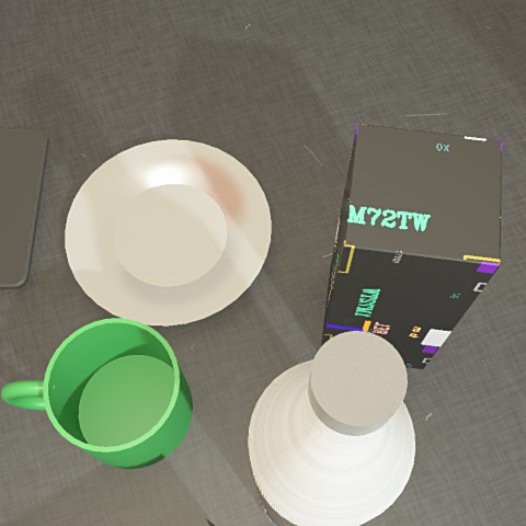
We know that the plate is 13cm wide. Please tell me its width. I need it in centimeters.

13cm.

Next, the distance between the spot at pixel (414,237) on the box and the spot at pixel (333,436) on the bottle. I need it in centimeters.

11.6cm.

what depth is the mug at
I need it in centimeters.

42.9cm.

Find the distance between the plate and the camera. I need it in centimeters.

47.1cm.

